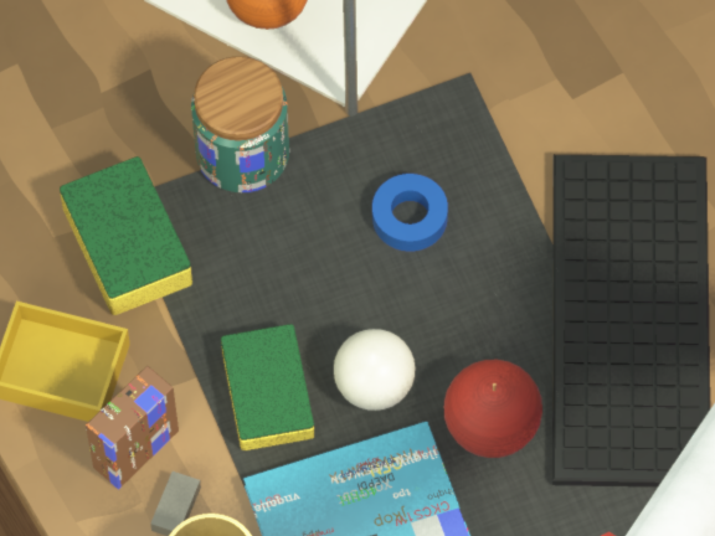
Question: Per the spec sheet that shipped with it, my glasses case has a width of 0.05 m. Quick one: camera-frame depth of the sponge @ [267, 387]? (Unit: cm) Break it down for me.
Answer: True size: about 6.2 cm
Opposite edges: (230, 394), (304, 380)
Size in the image = sqrt((304 - 230)^2 + (394 - 380)^2) = 75 px
Focal length: about 3830 px
Distance = focal length * true size / size in the image = 3830 * 6.2 / 75 = 316.6 cm
